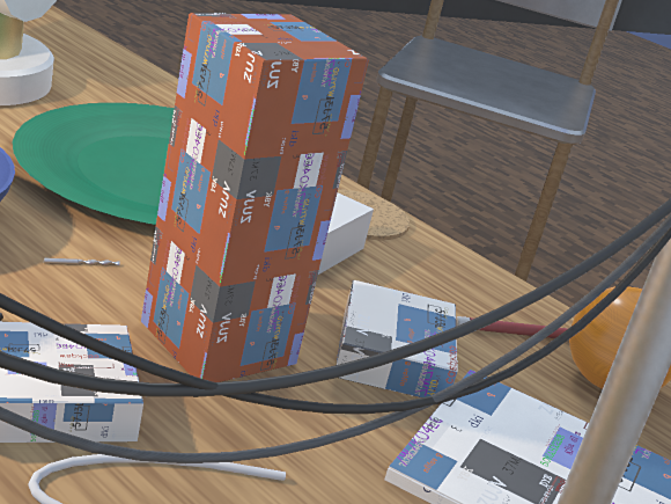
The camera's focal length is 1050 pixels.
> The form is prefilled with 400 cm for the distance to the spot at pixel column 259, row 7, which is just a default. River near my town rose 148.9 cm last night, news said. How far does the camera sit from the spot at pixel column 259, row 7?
about 421.3 cm
